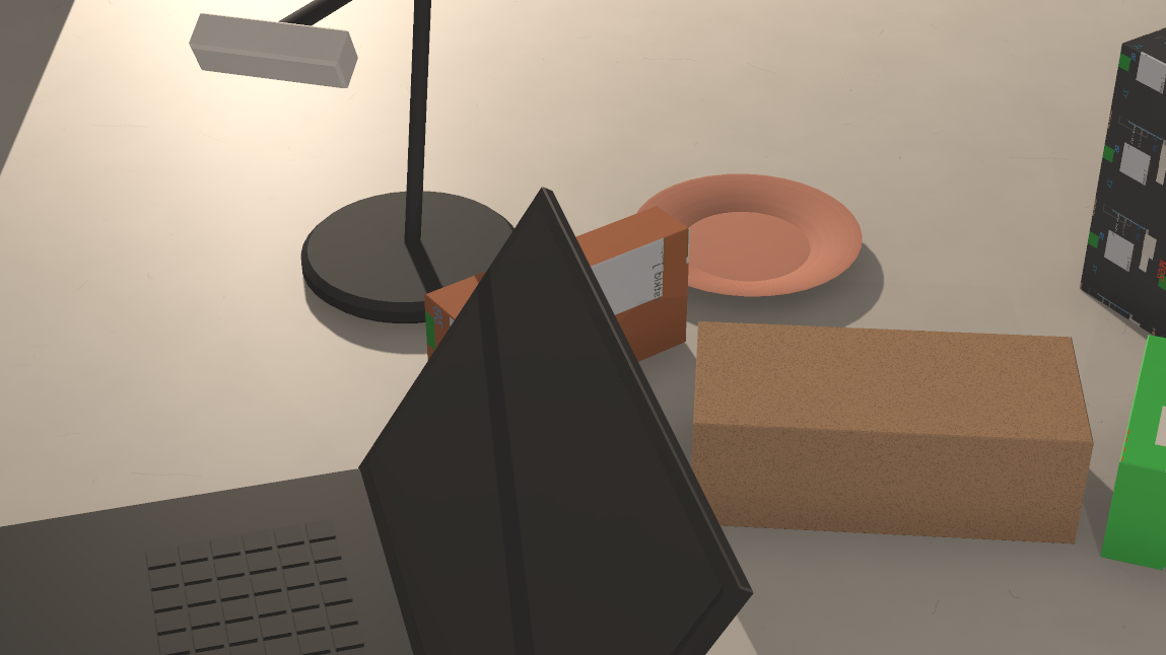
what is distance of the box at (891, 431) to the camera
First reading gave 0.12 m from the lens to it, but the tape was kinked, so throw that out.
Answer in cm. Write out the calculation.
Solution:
True size ≈ 22.8 cm
Edge pixels: (693, 421), (1092, 441)
Size in pixels = sqrt((1092 - 693)^2 + (441 - 421)^2) = 400 px
Focal length ≈ 2040 px
Depth = focal length * true size / size in pixels = 2040 * 22.8 / 400 = 116.3 cm
